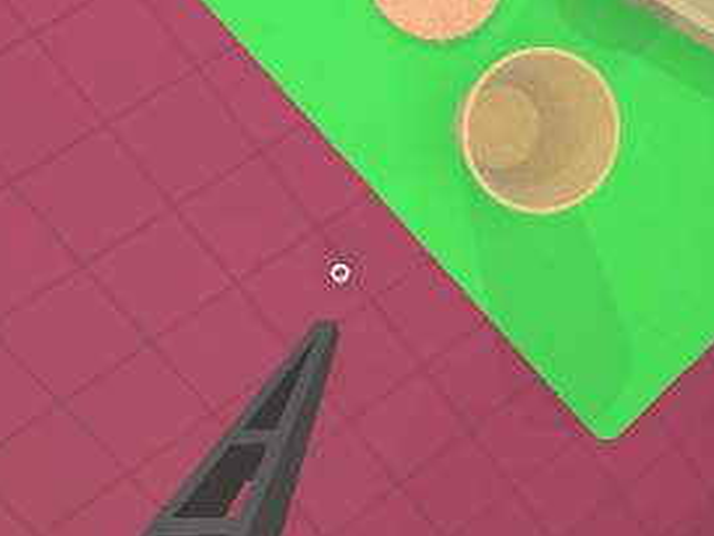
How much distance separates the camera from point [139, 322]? Approximately 41.5 cm
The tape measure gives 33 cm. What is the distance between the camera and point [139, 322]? 33 cm
